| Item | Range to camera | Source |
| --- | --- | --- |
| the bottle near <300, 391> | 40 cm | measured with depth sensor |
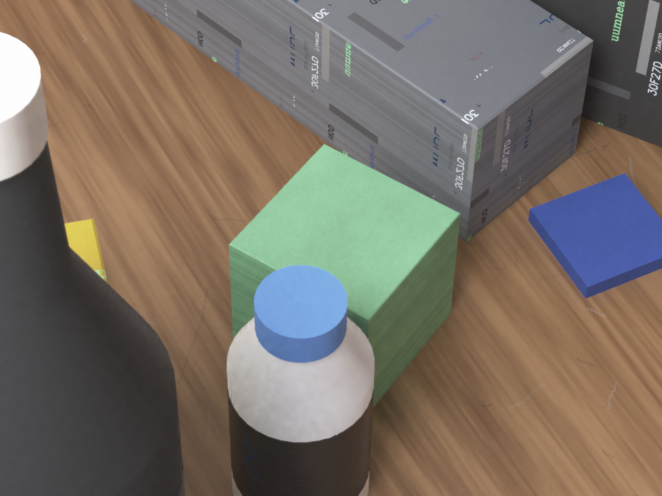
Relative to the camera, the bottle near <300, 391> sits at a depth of 40 cm.
